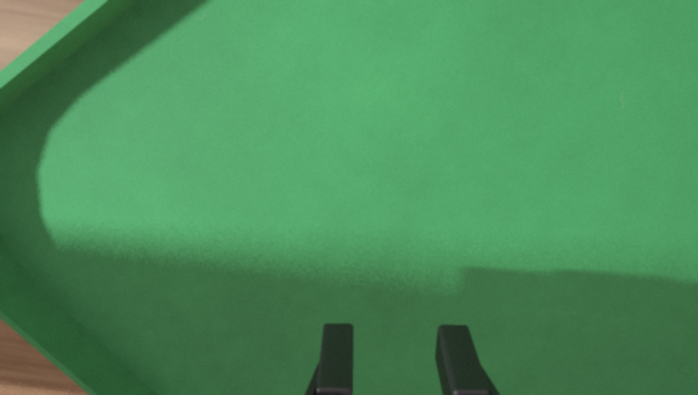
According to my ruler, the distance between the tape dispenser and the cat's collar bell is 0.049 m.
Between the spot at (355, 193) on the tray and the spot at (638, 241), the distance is 0.089 m.
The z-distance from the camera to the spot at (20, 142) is 0.135 m.
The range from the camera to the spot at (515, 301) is 0.15 m.
